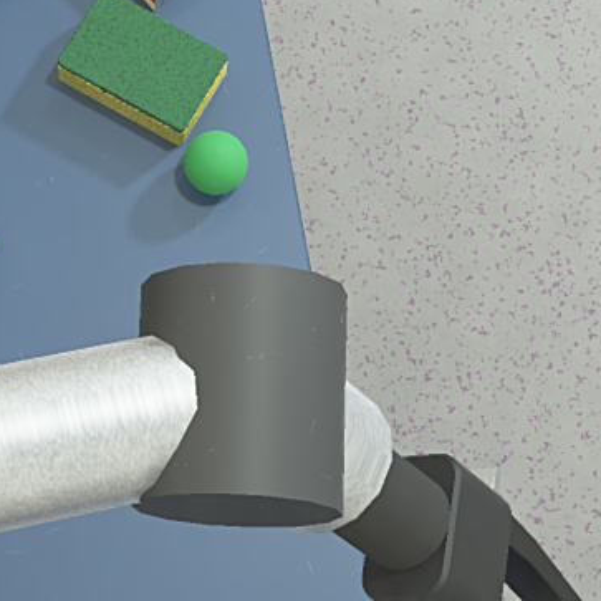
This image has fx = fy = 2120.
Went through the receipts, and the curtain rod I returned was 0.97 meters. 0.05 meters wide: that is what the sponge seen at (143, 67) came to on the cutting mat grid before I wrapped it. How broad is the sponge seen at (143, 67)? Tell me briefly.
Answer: 0.05 meters
